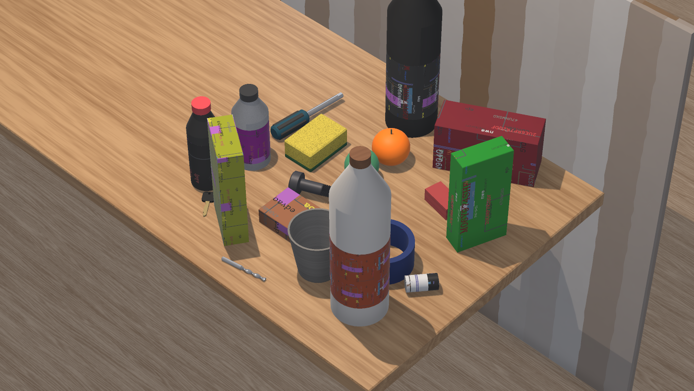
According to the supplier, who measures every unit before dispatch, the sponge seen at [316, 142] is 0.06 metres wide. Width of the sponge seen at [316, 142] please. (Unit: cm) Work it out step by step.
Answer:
Real size = 6.0 cm (from the question)
So the width is 6.0 cm.
